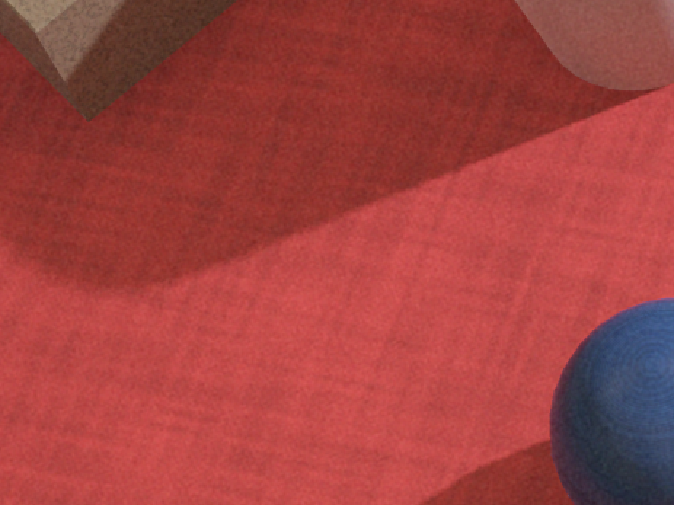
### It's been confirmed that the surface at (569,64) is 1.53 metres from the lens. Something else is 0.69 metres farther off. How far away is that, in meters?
It works out to 2.22 metres.

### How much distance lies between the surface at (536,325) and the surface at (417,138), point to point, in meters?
A straight line from the surface at (536,325) to the surface at (417,138) would be 0.09 metres long.

